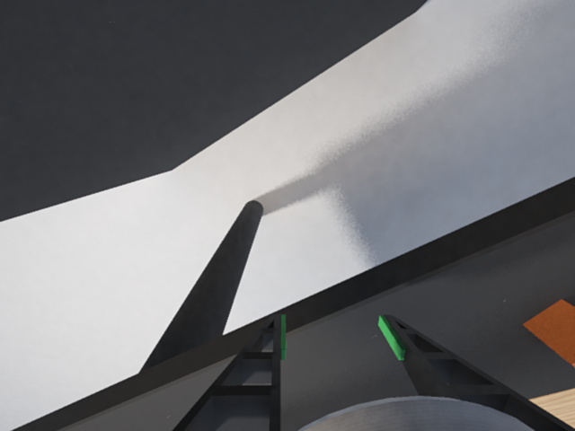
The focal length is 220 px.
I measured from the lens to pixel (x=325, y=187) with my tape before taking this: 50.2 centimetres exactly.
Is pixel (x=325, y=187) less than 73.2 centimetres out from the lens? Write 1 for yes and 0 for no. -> 1
